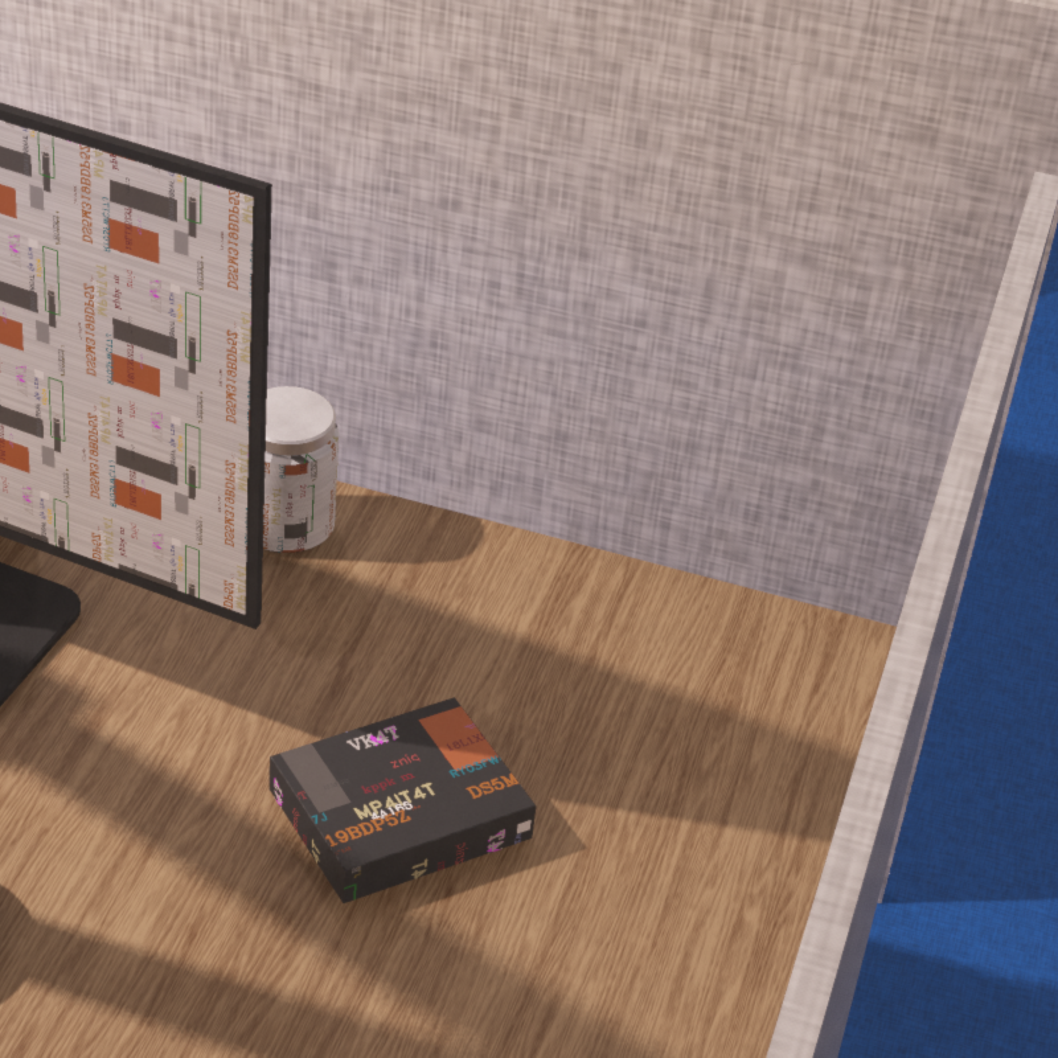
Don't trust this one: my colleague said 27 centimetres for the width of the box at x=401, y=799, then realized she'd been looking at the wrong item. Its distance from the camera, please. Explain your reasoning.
True size ≈ 16.2 cm
Opposite edges: (298, 832), (503, 761)
Size in the image = √((503 − 298)² + (832 − 761)²) = 217 px
Focal length ≈ 2560 px
Distance from the camera = focal length × true size / size in the image = 2560 × 16.2 / 217 = 191.1 cm
